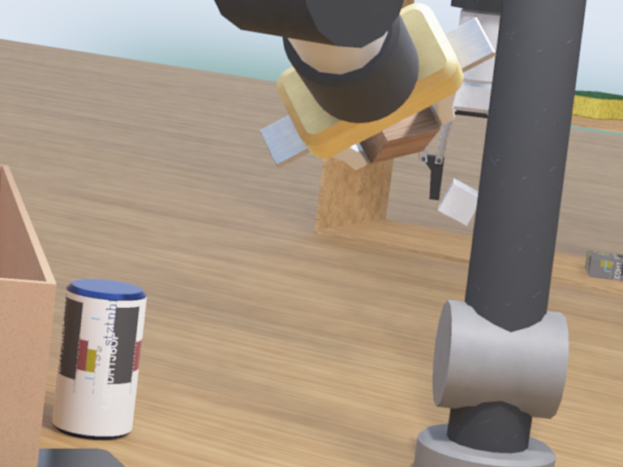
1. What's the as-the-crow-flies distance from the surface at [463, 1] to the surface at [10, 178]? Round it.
around 18 inches
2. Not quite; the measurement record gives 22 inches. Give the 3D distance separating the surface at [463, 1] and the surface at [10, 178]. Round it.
22 inches
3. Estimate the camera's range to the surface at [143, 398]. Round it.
around 77 inches
